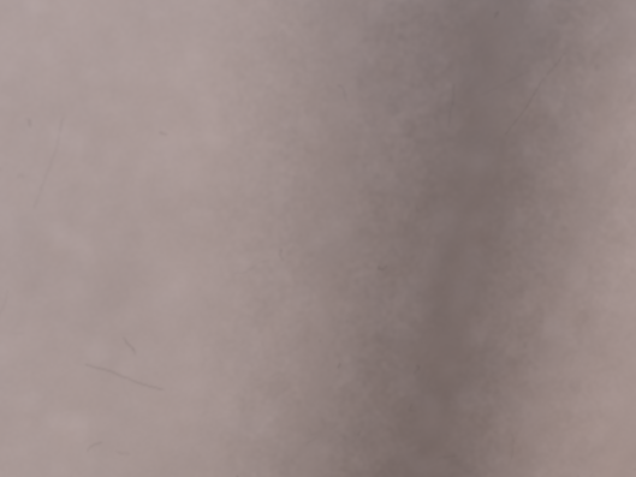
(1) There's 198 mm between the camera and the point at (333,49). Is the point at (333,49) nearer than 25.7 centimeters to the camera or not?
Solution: yes
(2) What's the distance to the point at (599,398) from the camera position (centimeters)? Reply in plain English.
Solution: Depth: 29.2 centimeters.
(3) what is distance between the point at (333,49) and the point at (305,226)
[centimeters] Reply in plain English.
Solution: 3.4 centimeters
